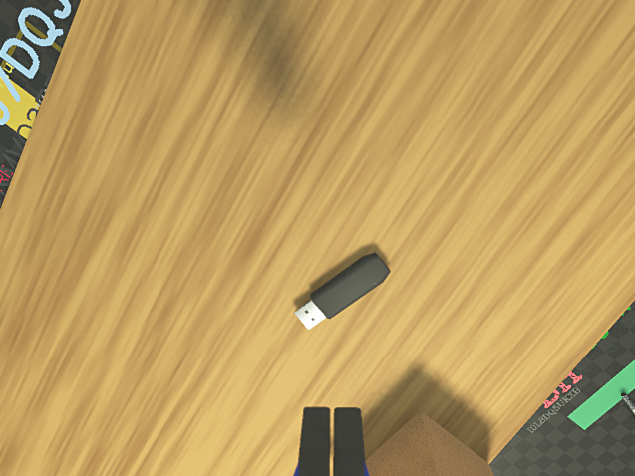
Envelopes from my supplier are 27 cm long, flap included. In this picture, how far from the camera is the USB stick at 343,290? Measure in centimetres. Depth: 21.4 cm.
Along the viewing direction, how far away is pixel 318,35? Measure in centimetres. About 18.7 cm.
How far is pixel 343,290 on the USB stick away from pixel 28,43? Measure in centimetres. Around 18.5 cm.
